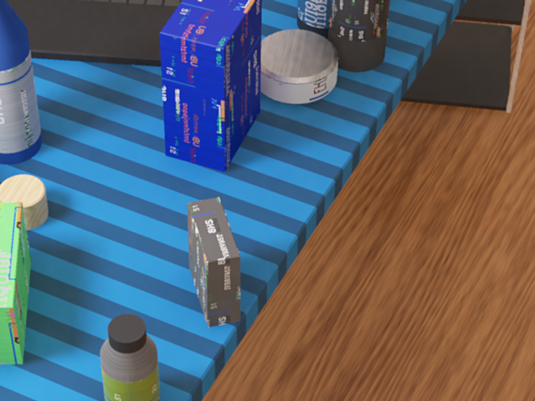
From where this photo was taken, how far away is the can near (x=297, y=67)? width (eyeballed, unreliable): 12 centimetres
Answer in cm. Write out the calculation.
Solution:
Real span ≈ 7.6 cm
Edges: (261, 66), (337, 67)
Span in the image = √((337 − 261)² + (67 − 66)²) = 76 px
Focal length ≈ 1480 px
Depth = focal length × real span ÷ span in the image = 1480 × 7.6 ÷ 76 = 148.0 cm
